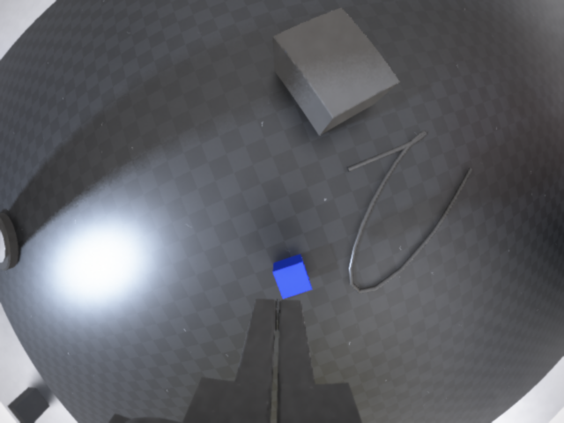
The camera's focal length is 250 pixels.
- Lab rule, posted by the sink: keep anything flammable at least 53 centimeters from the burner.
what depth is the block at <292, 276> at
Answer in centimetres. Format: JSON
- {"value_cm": 21}
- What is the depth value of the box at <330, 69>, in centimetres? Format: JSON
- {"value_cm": 15.8}
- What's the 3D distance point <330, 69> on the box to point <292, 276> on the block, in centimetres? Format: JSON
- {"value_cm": 16.6}
